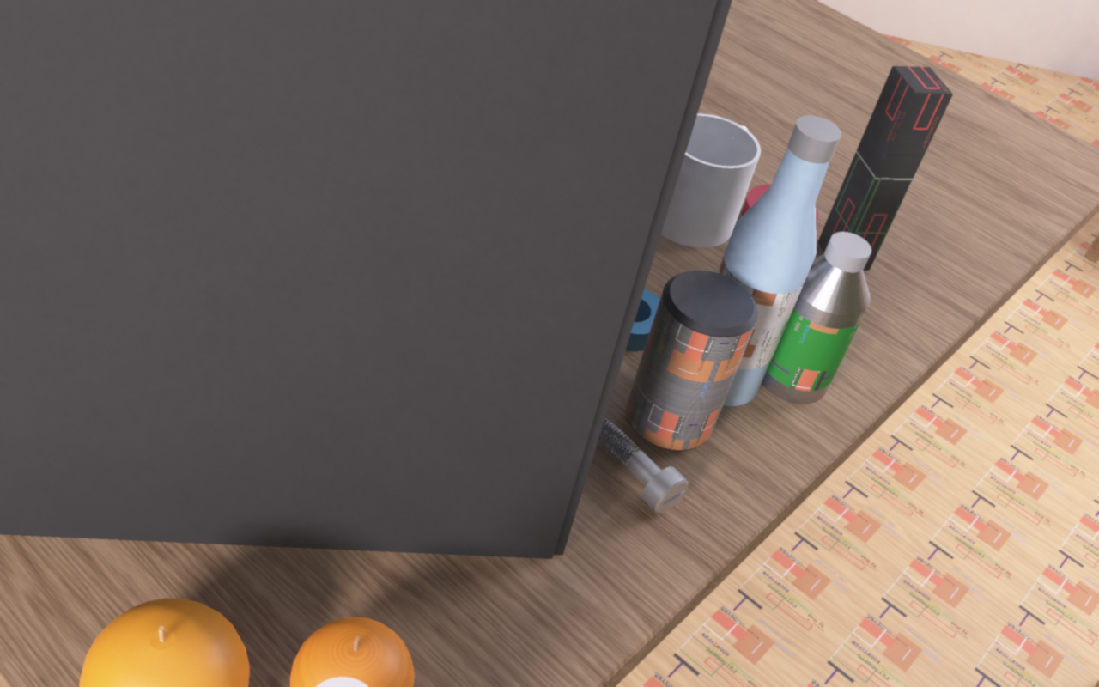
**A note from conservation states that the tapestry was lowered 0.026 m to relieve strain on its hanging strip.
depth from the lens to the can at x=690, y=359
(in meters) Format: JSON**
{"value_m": 0.762}

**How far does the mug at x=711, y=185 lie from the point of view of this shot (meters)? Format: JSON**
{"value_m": 0.966}

